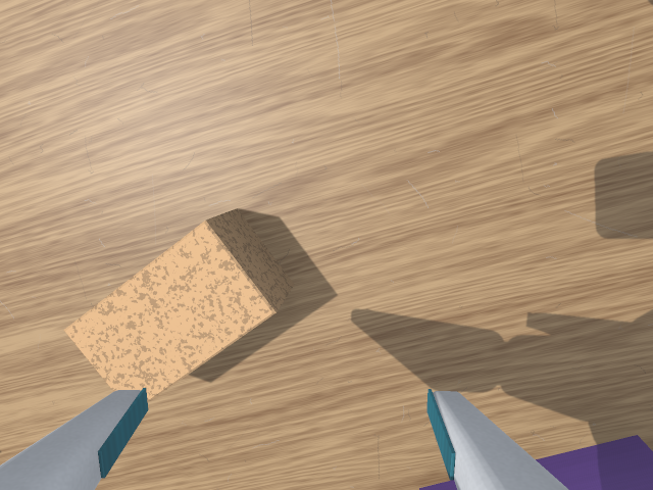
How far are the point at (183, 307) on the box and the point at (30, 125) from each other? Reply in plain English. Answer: Straight-line distance, the point at (183, 307) on the box to the point at (30, 125): 11.2 cm.
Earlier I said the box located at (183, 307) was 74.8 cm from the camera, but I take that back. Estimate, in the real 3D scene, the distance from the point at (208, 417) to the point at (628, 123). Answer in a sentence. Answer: Going straight from the point at (208, 417) to the point at (628, 123) covers 21.5 cm.
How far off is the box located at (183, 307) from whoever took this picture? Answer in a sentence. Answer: The depth at the box located at (183, 307) is 17.3 cm.
